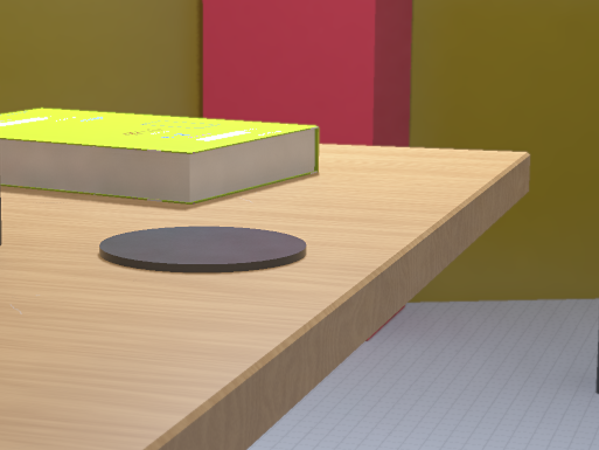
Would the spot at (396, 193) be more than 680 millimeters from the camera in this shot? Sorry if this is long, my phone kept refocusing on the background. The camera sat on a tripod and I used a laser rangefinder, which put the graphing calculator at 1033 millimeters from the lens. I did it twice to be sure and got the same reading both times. Yes
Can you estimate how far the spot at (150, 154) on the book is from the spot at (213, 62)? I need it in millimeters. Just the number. 2458
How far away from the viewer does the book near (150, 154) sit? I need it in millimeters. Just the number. 951
